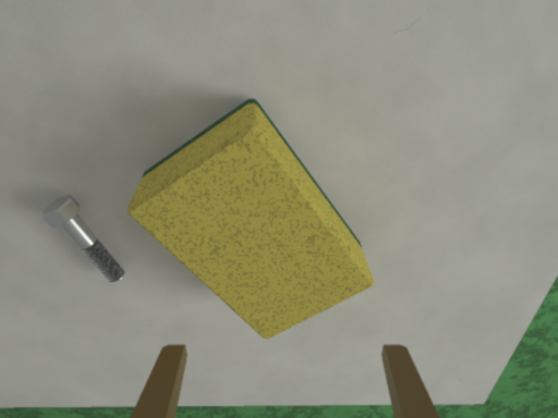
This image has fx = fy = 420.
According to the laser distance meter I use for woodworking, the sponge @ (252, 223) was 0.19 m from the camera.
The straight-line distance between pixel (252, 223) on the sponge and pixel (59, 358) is 0.193 m.
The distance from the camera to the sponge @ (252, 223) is 0.19 m.
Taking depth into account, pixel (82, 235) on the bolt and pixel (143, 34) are 0.106 m apart.
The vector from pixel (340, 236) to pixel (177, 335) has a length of 0.145 m.
